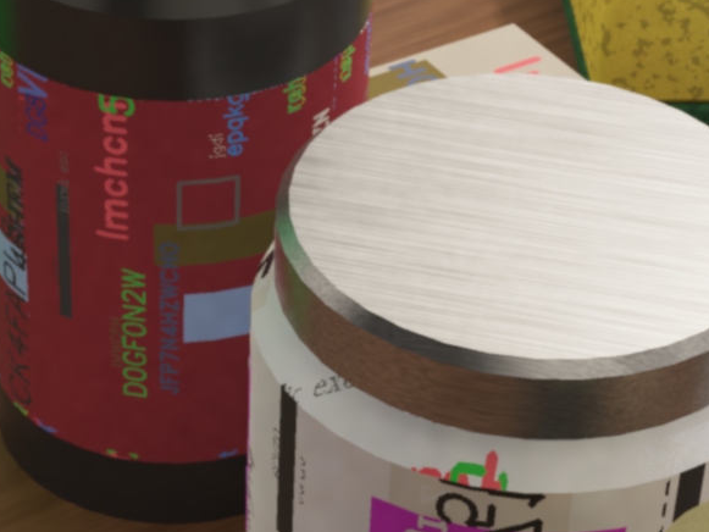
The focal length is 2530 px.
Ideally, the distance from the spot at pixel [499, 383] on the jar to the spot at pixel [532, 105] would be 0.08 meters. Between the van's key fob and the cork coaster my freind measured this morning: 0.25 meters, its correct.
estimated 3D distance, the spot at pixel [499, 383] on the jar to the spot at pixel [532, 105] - 0.07 meters
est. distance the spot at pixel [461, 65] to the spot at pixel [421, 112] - 0.12 meters
